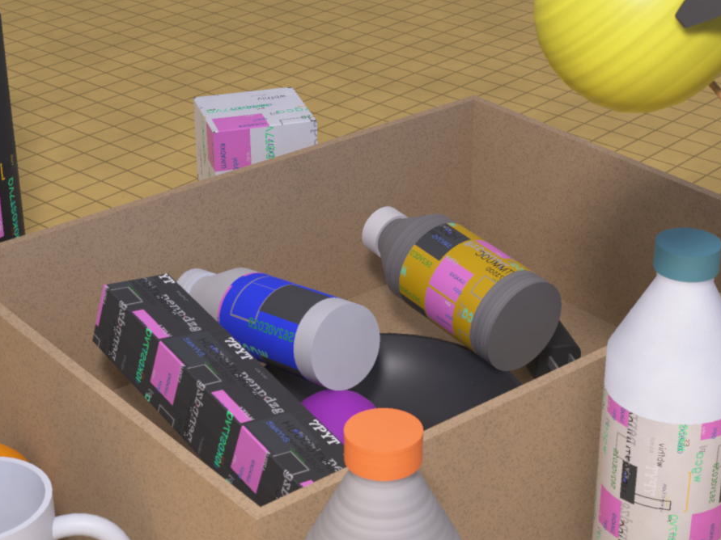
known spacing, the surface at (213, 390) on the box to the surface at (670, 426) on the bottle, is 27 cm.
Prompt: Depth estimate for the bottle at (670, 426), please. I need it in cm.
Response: approximately 85.3 cm

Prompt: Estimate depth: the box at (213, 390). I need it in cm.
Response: approximately 93.1 cm

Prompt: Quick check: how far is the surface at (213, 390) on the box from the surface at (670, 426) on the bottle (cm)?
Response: 27 cm

